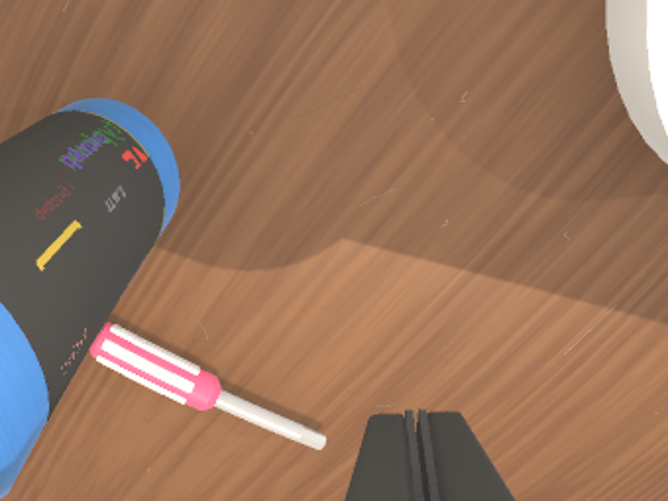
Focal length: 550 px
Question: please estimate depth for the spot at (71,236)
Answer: Close to 3.9 in.

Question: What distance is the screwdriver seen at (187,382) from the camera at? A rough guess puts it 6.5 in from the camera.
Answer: Approximately 7.1 in.

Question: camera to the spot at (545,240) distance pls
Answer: I'd say 6.5 in.

